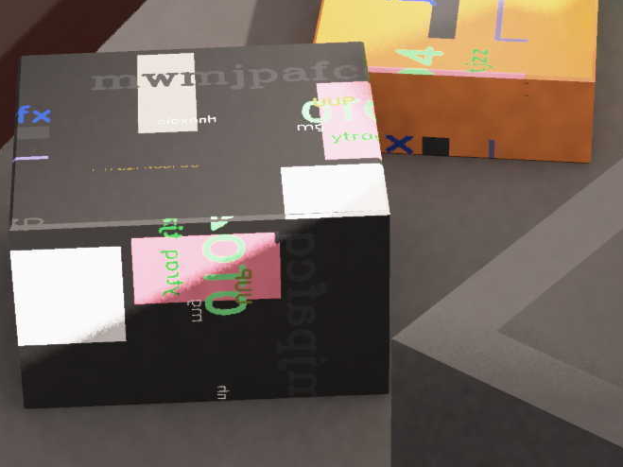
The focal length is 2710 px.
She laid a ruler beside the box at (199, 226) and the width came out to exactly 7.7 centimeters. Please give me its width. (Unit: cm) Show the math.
Real size ≈ 7.7 cm (as stated)
No estimate is needed, so the answer is 7.7 cm.
